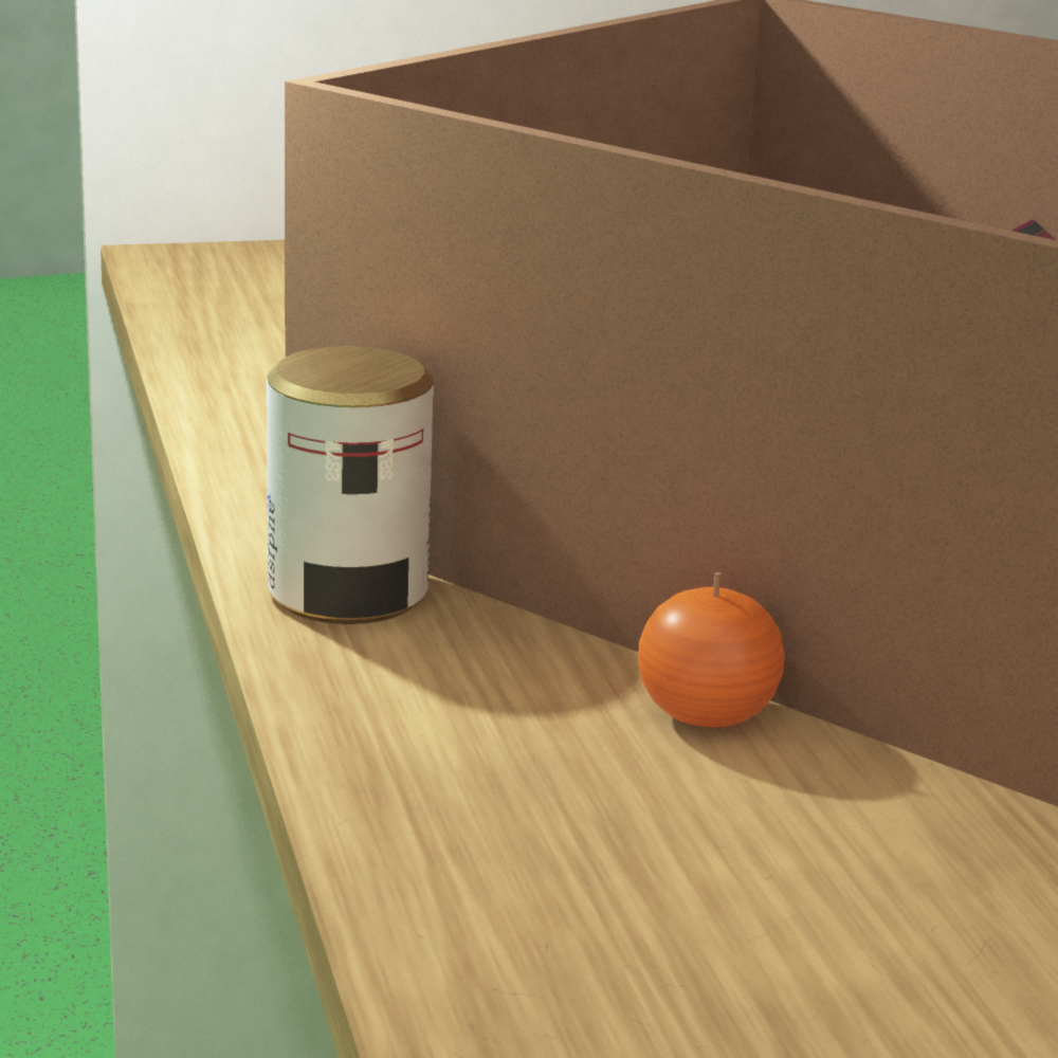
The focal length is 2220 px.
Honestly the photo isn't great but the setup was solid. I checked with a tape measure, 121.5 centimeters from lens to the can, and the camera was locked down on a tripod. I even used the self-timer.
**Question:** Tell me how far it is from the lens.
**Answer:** 121.5 centimeters.

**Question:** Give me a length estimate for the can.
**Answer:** About 15.8 centimeters.

